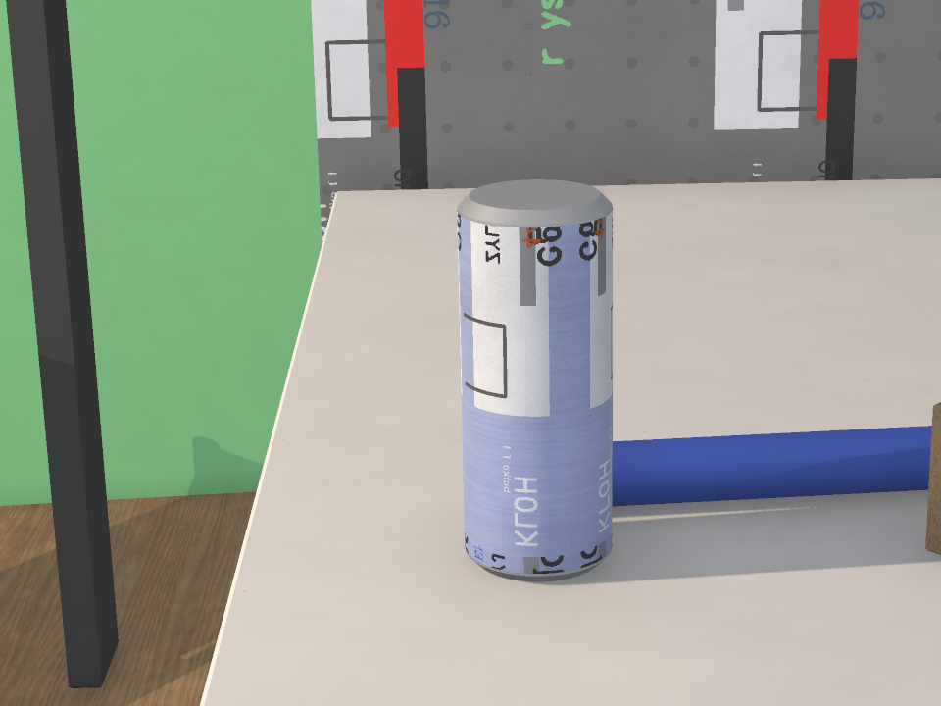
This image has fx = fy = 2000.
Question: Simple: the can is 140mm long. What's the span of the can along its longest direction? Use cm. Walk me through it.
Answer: True span = 14.0 cm (as stated)
There's nothing to calculate: the length is 14.0 cm.
